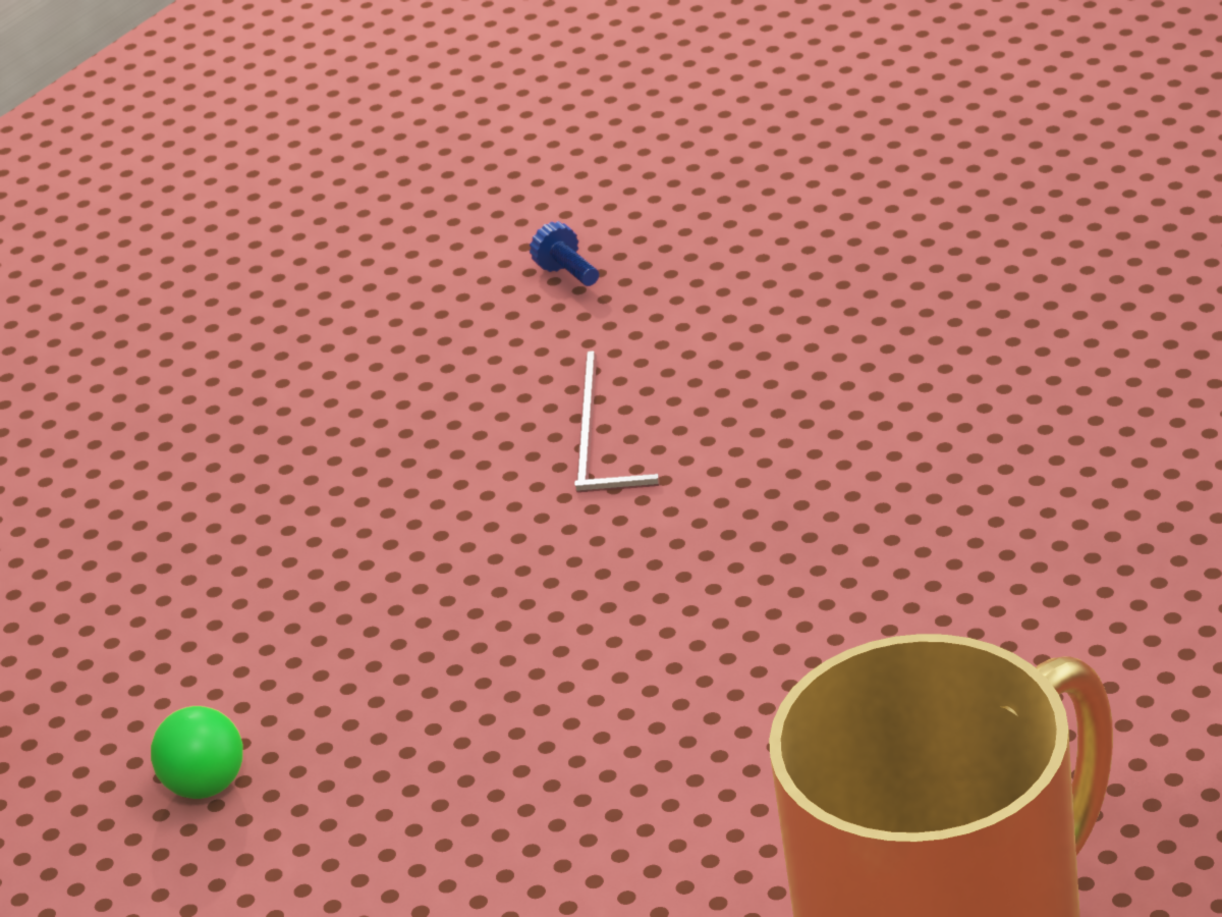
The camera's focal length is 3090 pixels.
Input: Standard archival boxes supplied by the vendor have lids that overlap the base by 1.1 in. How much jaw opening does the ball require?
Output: 1.1 in.
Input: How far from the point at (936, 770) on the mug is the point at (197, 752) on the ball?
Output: 9.7 in.
